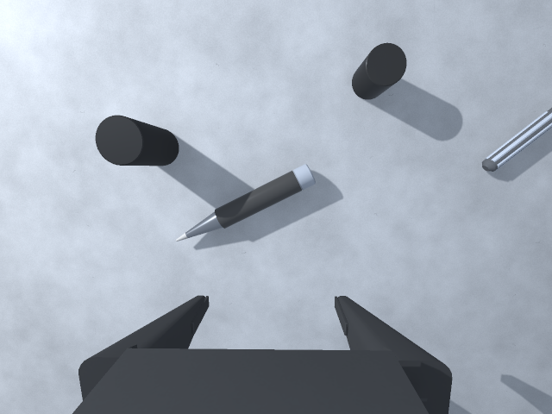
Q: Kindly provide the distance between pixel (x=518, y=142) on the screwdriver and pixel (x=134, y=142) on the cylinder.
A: 284 mm.
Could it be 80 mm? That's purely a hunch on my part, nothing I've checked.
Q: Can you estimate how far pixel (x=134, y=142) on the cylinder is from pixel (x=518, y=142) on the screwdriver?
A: 284 mm.
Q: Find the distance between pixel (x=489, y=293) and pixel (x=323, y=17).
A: 278 mm.
